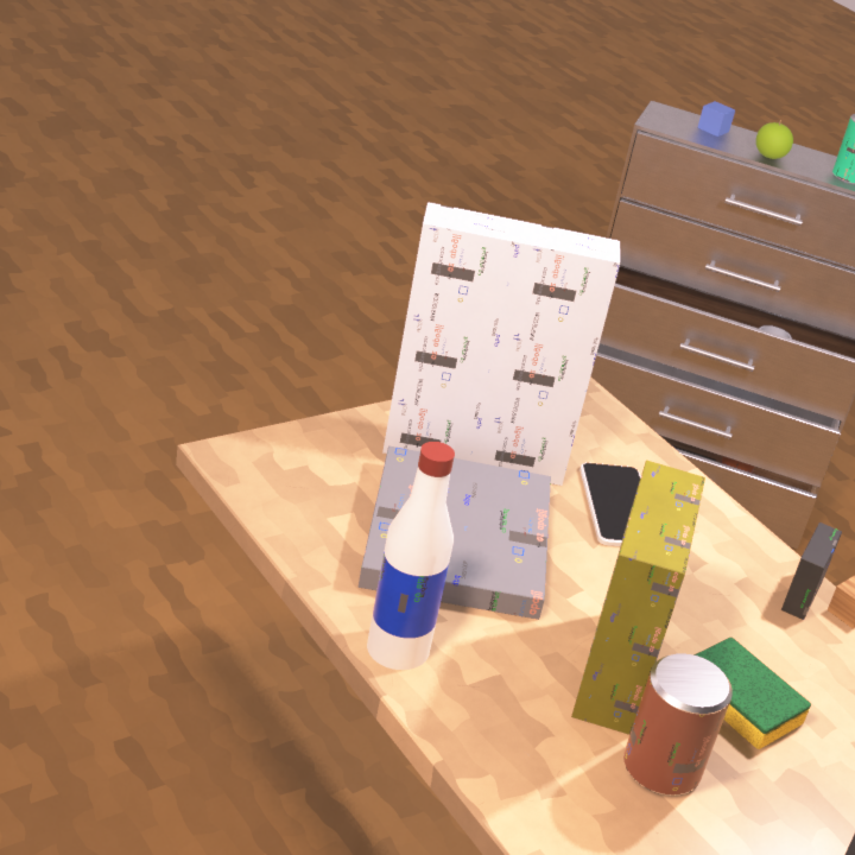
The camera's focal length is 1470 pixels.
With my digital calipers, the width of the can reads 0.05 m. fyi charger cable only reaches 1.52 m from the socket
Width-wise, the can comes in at 0.05 m.
